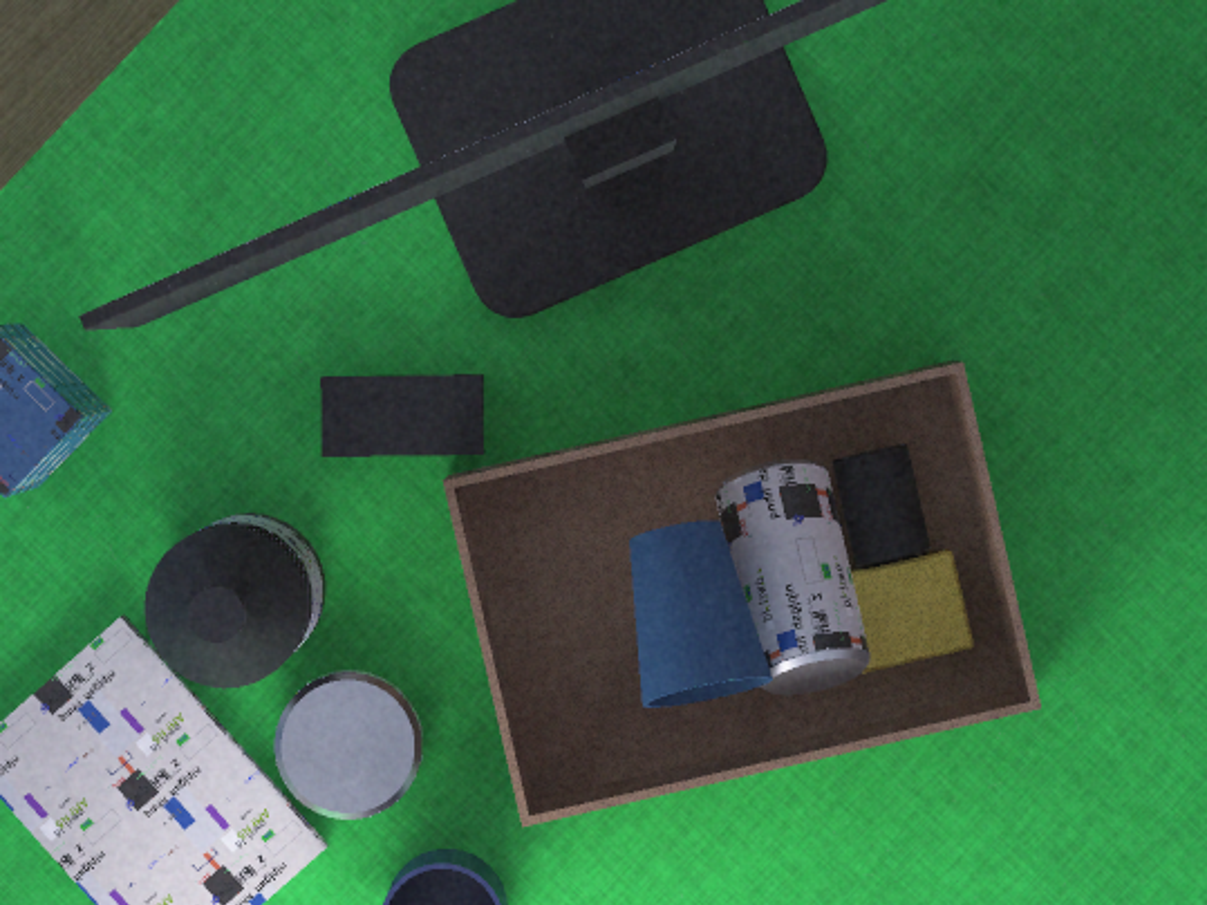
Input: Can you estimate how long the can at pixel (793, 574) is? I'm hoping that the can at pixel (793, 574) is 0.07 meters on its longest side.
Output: About 0.13 meters.
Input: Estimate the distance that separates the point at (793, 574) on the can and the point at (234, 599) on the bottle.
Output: About 0.37 meters.
